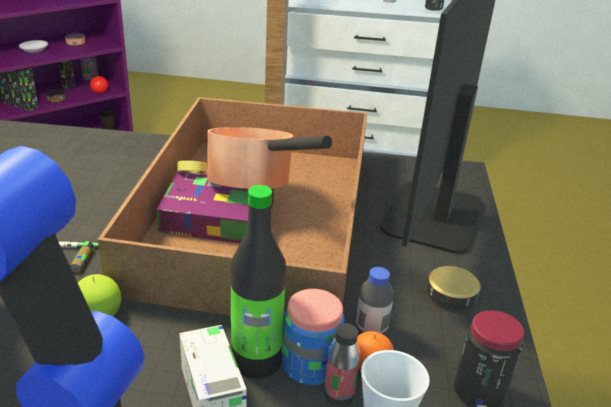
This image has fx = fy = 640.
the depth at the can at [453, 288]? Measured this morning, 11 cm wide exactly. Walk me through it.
Physical size ~ 11.0 cm, as given
Opposite edges: (428, 282), (478, 294)
Apparent size = sqrt((478 - 428)**2 + (294 - 282)**2) = 51 px
Distance from the camera = focal length * physical size / apparent size = 640 * 11.0 / 51 = 138.0 cm
